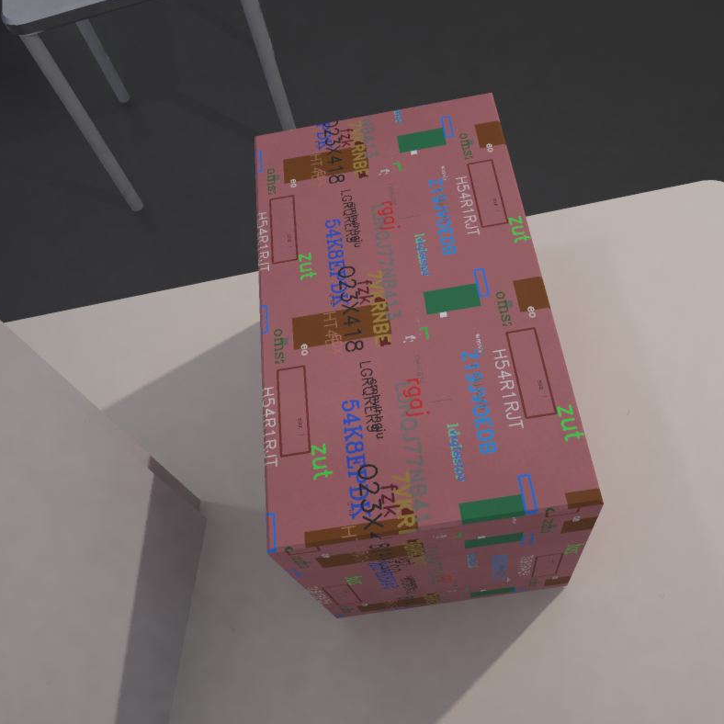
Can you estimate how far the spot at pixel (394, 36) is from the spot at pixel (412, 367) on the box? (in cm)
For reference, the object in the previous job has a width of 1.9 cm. Approximately 180.7cm.
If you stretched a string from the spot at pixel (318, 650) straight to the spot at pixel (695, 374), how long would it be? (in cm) 15.2cm
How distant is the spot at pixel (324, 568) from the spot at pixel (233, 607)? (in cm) My estimate is 7.2cm.
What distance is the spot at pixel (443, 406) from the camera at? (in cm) Around 15.4cm.
